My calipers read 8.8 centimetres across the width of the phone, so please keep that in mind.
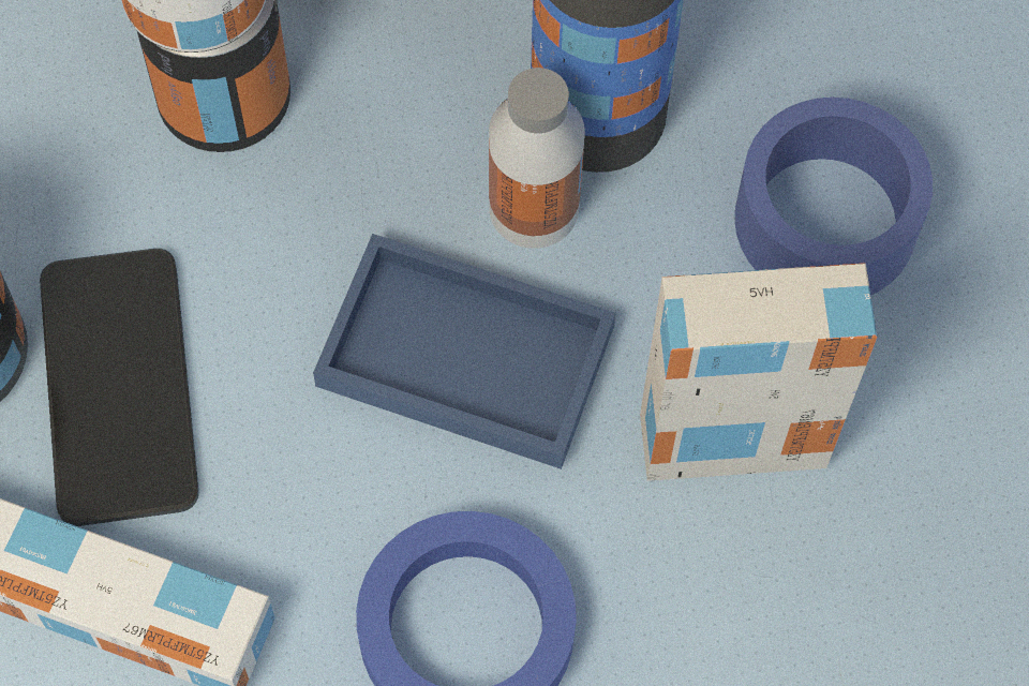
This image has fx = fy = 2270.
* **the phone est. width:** 8.8 centimetres
